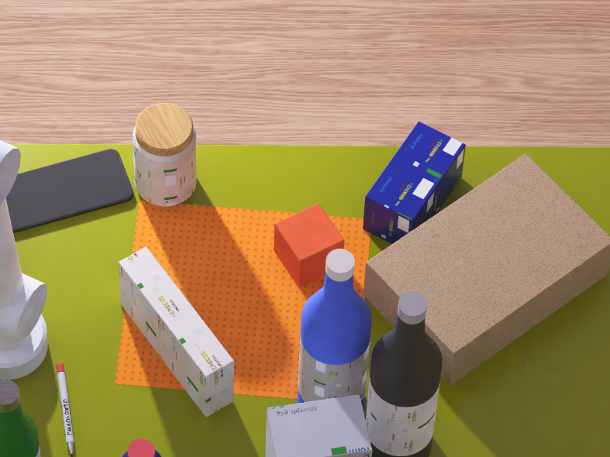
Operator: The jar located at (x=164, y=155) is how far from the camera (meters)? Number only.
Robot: 3.43
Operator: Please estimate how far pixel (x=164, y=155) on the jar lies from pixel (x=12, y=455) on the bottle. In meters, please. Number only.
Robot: 0.44
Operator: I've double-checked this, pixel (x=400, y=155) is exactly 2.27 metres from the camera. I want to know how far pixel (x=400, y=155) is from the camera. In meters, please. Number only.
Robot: 2.27
